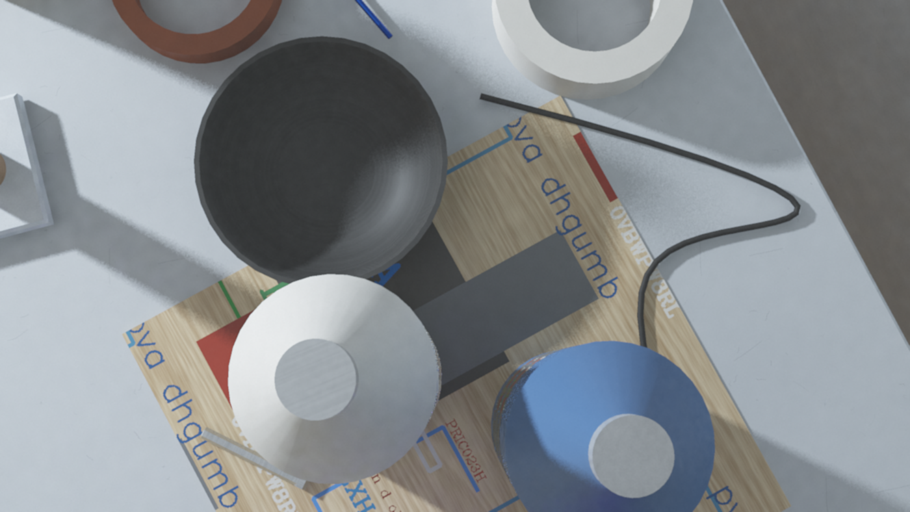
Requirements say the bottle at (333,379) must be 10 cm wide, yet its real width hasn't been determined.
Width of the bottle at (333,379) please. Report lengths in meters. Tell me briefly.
About 0.086m.

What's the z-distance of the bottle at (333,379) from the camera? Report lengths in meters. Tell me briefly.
Depth: 0.531m.

